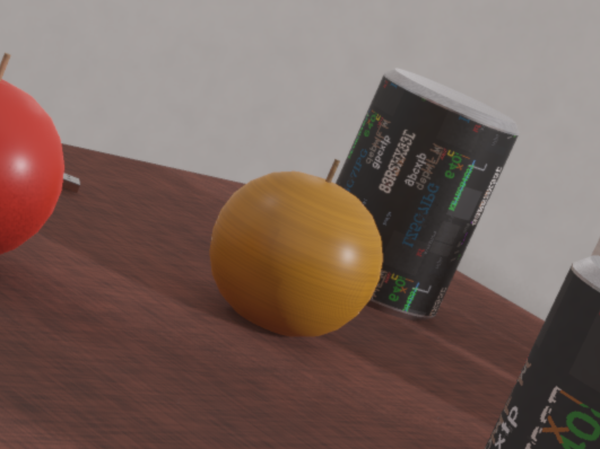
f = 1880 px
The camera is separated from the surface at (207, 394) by 66.5 cm.
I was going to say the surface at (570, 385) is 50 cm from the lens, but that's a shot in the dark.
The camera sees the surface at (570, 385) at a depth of 54.1 cm.
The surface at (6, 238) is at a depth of 67.8 cm.
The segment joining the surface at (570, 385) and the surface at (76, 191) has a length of 39.6 cm.
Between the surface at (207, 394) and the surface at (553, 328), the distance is 15.7 cm.
